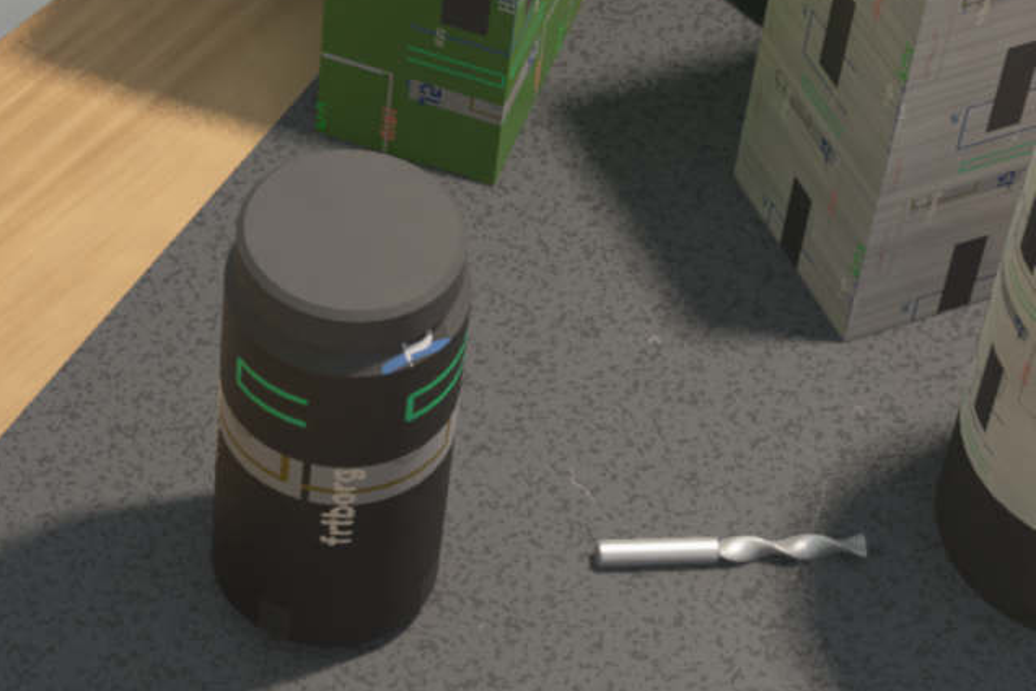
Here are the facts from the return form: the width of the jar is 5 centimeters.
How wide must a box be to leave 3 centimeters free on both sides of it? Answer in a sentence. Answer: That would be 11 centimeters.
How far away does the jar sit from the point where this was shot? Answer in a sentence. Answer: The depth of the jar is 76.6 centimeters.
